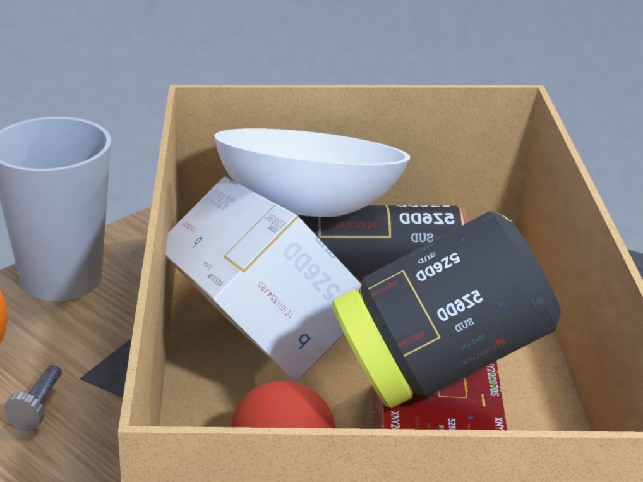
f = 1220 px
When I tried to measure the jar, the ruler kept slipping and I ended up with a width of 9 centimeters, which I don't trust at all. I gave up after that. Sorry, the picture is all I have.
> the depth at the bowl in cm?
72.9cm
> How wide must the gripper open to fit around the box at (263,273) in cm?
6.7cm
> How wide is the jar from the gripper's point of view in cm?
6.4cm
